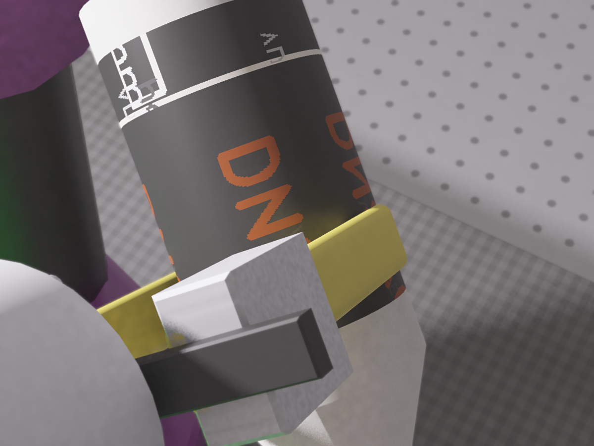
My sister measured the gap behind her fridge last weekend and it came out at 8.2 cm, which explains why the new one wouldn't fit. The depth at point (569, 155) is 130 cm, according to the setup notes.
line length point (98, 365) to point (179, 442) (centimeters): 40
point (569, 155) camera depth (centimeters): 130
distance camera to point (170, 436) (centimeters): 52
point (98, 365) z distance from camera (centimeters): 13.1
